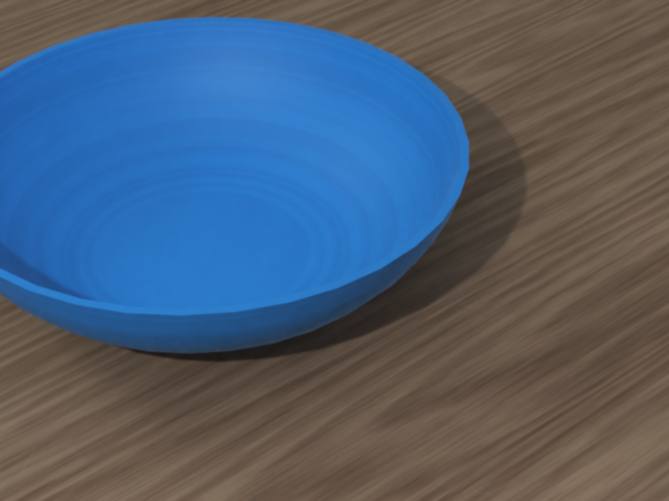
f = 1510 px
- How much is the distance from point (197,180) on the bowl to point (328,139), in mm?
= 52
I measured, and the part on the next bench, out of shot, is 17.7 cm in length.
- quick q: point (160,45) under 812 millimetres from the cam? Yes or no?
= yes
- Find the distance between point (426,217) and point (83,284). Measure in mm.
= 119
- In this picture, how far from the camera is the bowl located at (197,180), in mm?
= 567
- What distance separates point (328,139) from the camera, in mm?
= 566
